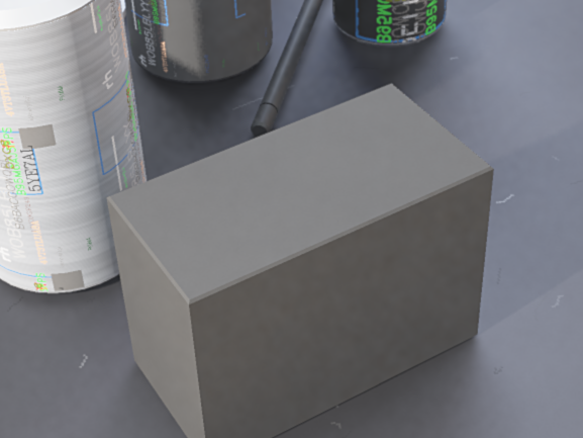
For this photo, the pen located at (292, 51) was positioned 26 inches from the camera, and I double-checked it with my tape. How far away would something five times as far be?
130 inches
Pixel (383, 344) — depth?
19 inches
